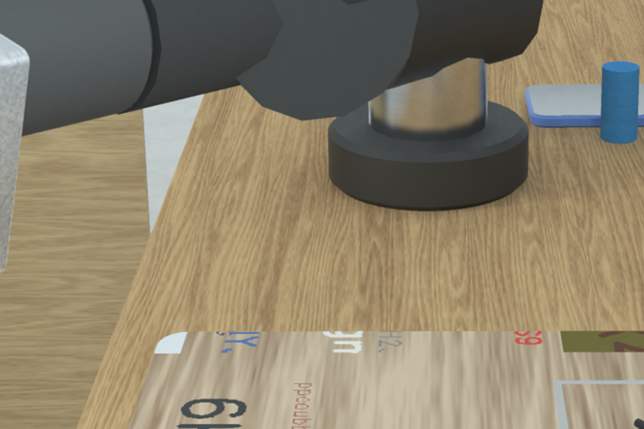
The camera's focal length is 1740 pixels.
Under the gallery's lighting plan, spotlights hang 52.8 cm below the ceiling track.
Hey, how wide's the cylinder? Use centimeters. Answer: about 2.3 cm
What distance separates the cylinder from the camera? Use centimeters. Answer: about 109.7 cm
